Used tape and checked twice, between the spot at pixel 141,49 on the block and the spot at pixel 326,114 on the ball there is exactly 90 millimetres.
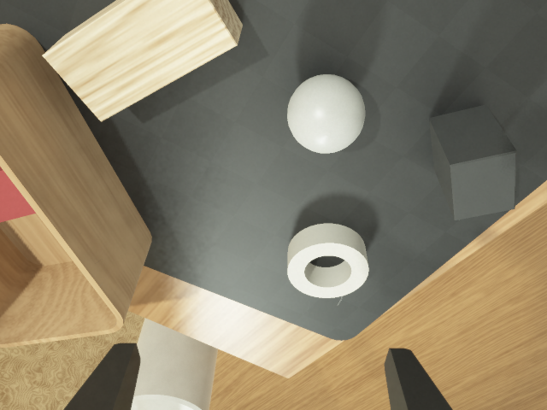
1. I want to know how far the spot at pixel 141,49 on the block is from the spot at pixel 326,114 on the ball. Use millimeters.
90 millimetres
